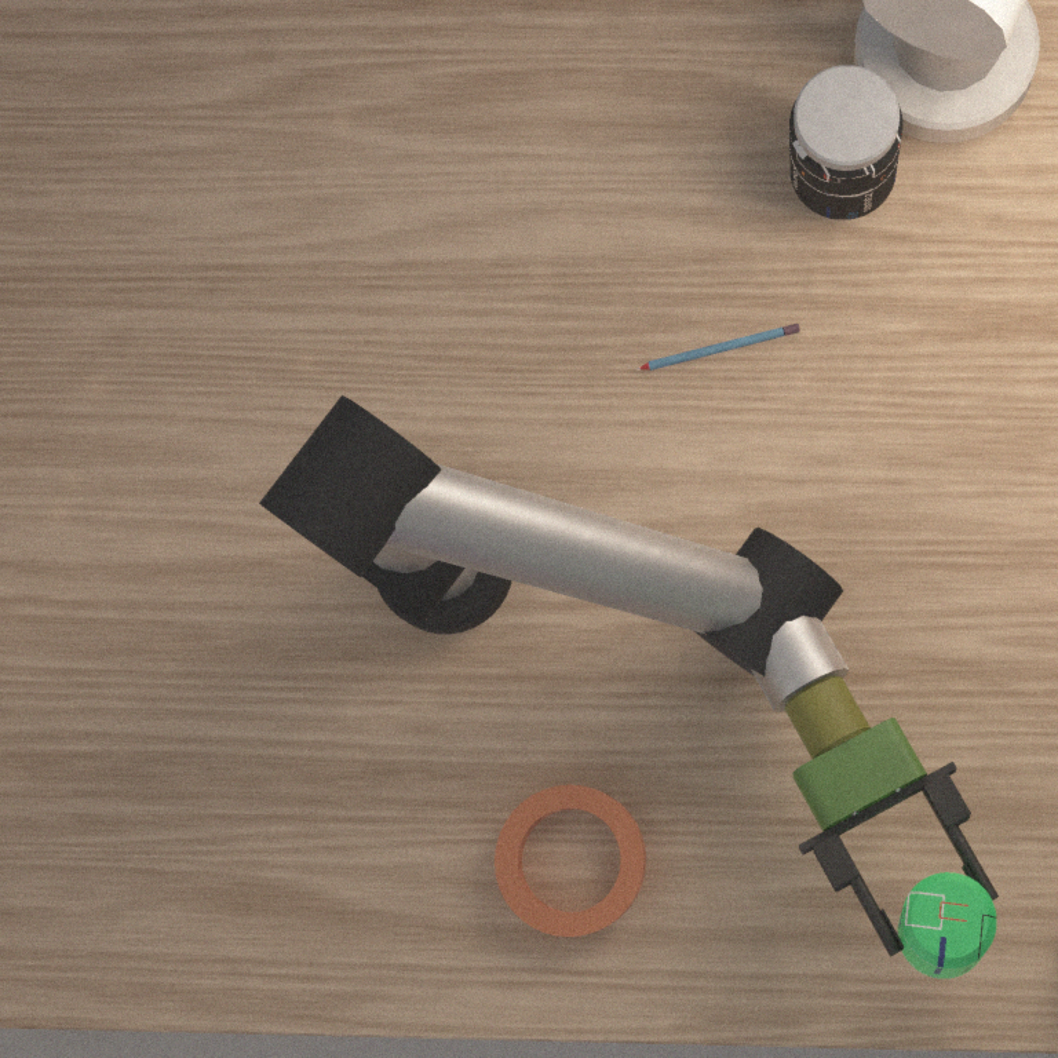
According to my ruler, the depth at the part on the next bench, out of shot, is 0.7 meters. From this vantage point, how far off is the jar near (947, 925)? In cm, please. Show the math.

Real span ~ 6.1 cm
Edges: (906, 899), (985, 952)
Span in the image = sqrt((985 - 906)**2 + (952 - 899)**2) = 95 px
Focal length ~ 1960 px
Depth = focal length * real span / span in the image = 1960 * 6.1 / 95 = 125.9 cm
